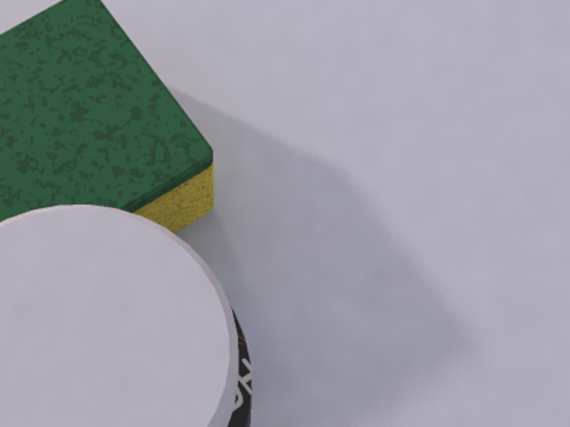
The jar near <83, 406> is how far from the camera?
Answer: 38 cm
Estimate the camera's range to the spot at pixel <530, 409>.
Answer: 49 cm
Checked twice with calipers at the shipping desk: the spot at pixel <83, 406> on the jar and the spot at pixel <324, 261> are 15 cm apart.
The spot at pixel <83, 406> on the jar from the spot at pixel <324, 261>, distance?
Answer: 15 cm
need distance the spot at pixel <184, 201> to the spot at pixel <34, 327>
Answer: 12 cm
